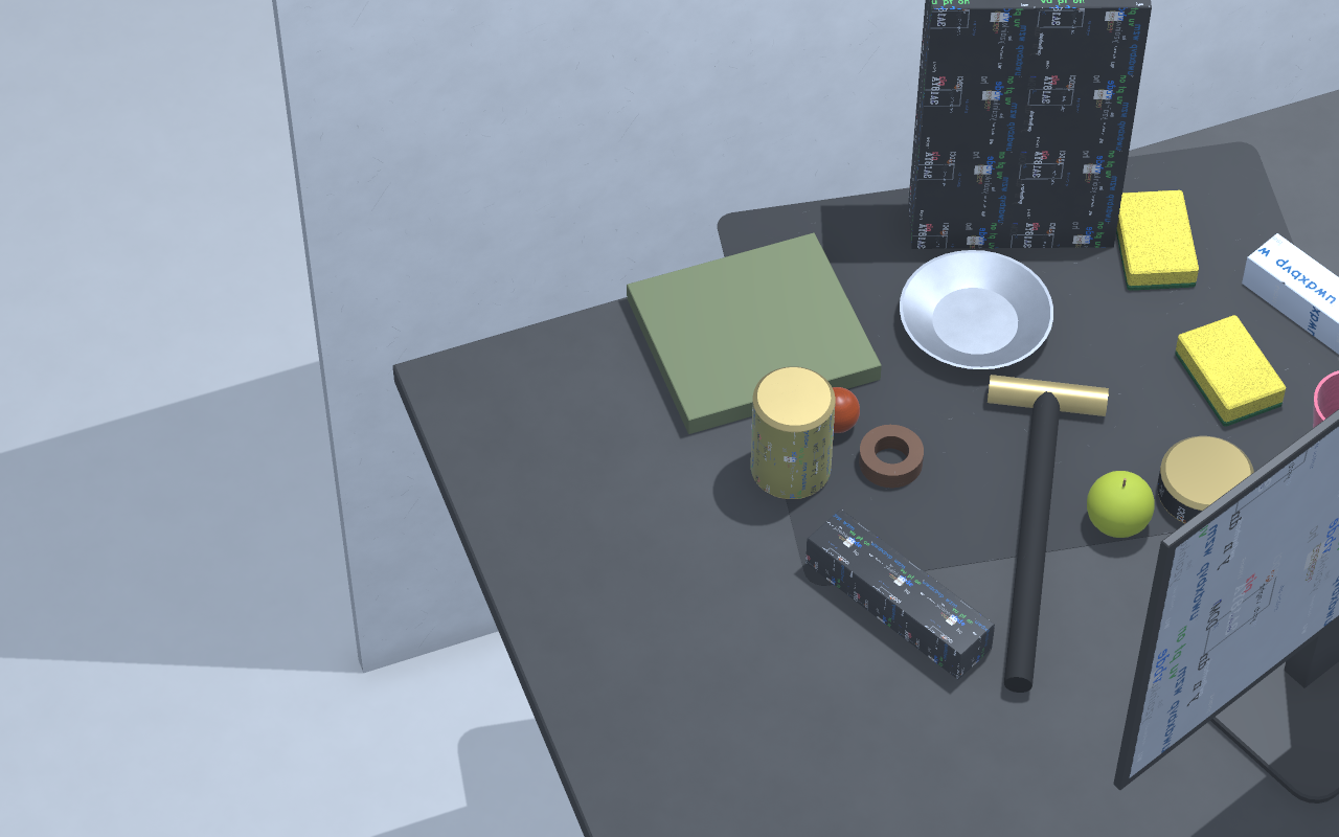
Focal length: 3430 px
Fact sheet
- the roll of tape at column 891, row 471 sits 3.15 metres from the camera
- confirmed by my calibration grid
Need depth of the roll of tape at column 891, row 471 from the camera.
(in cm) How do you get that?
Distance = 315.0 cm (as stated)
Answer: 315.0 cm
